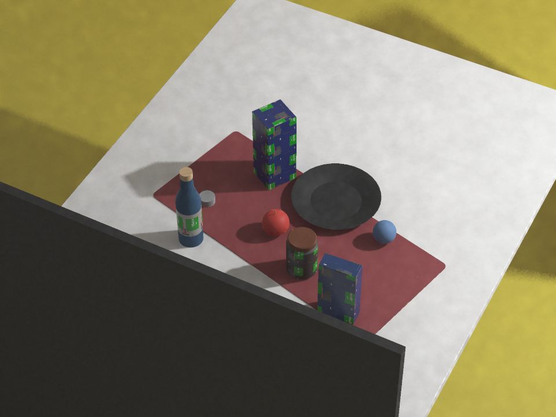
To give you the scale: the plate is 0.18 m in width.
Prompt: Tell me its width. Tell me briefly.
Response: The width of the plate is 0.18 m.

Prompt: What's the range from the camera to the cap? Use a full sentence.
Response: The z-distance from the camera to the cap is 2.85 m.

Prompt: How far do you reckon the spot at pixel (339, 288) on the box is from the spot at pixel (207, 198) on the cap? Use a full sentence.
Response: Going straight from the spot at pixel (339, 288) on the box to the spot at pixel (207, 198) on the cap covers 0.4 m.

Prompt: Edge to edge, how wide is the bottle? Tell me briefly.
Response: For the bottle, the width is 0.05 m.

